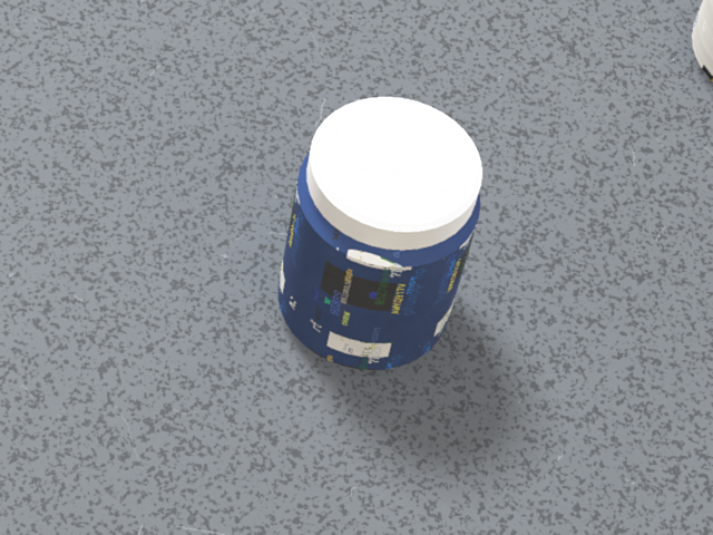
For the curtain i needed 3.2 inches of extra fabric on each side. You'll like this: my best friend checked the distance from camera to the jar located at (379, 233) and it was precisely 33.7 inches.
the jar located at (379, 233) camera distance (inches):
33.7
